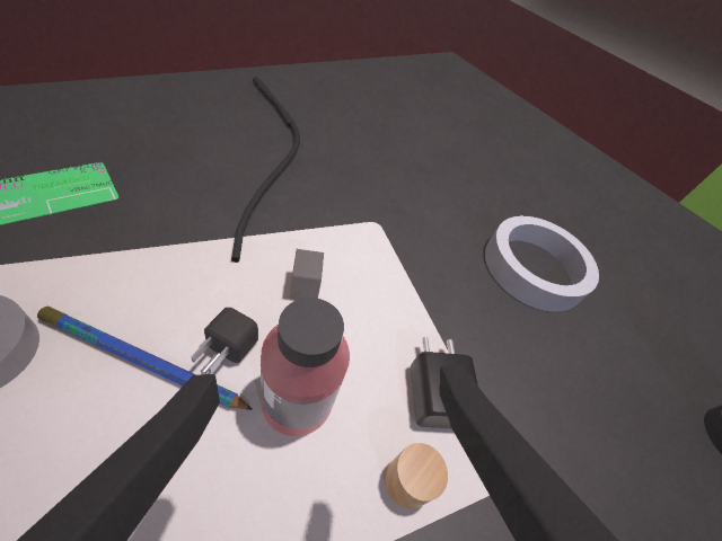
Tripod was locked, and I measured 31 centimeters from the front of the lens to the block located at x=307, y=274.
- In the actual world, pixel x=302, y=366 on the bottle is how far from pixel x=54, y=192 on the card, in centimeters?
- 32.9 centimetres.
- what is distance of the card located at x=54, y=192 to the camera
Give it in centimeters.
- 35.5 centimetres.
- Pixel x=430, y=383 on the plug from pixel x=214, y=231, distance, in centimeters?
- 24.5 centimetres.
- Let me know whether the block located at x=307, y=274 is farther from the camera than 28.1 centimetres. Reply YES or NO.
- YES.
